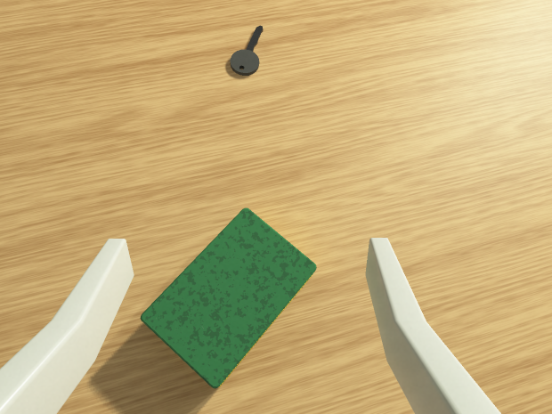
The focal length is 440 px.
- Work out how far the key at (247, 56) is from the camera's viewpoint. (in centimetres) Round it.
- Maybe 35 centimetres.
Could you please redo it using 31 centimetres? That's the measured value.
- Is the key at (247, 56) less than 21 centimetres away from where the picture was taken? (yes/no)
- no
